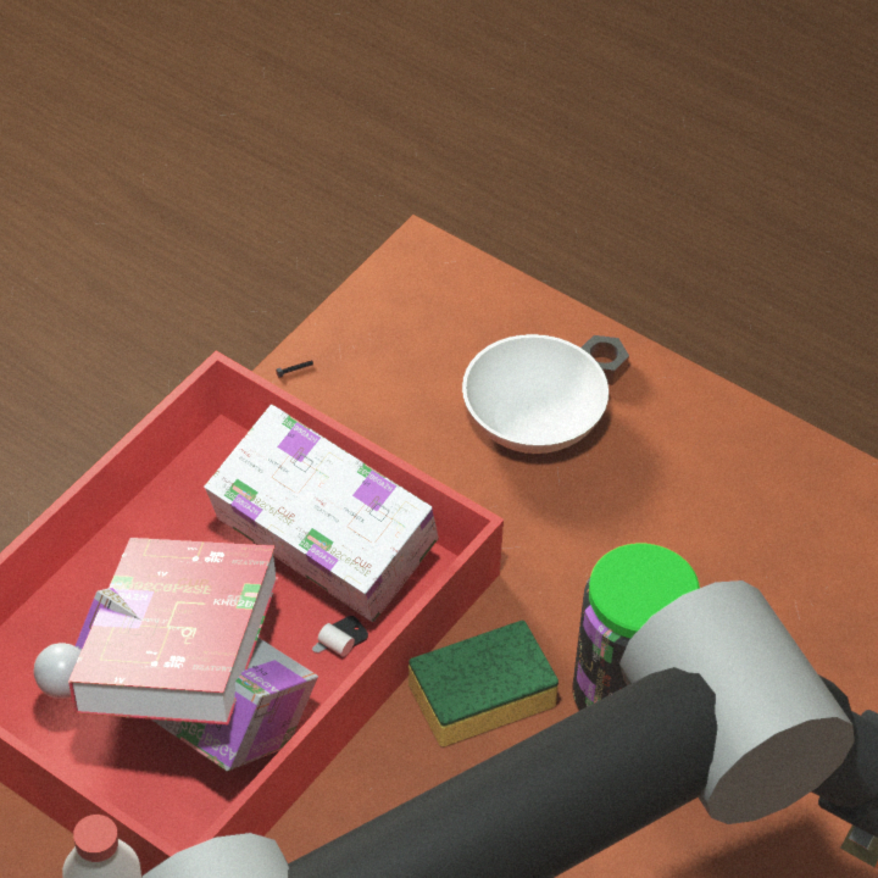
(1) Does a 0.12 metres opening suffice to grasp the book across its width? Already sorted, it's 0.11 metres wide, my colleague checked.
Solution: Yes
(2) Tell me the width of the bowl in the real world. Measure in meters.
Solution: 0.11 metres
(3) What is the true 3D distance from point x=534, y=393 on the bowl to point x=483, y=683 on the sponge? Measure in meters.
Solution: I get 0.29 metres.
